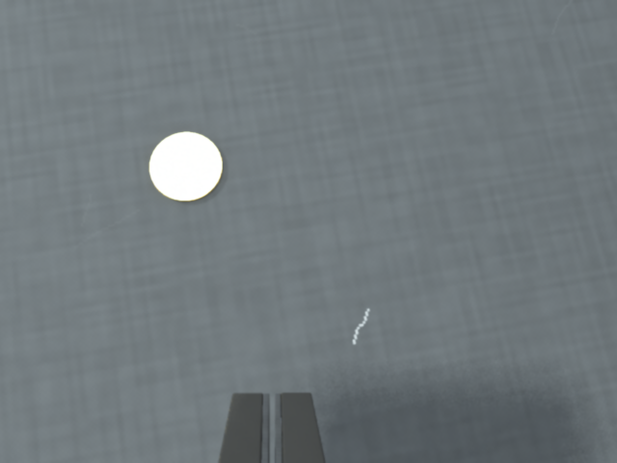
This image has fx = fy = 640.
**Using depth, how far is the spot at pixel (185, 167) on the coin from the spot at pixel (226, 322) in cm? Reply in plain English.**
Roughly 6 centimetres in a straight line.

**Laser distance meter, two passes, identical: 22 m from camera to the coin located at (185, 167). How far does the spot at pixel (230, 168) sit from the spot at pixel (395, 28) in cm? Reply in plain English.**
approx 8 centimetres

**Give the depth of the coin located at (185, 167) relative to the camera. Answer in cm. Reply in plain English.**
It looks closer to 22 centimetres, so I'd double-check that 22 m.

